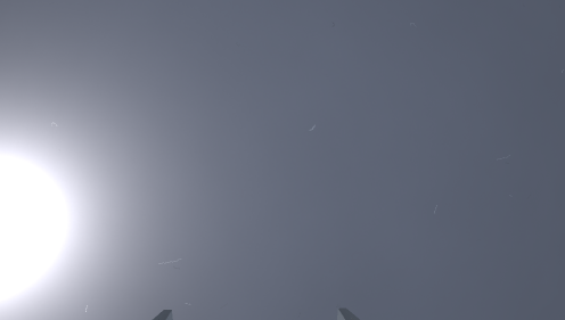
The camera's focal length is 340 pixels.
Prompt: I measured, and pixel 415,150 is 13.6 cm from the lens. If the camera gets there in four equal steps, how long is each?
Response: 3.4 cm

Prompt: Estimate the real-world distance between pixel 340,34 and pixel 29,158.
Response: 14.2 cm

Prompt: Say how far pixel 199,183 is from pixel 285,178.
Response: 3.3 cm

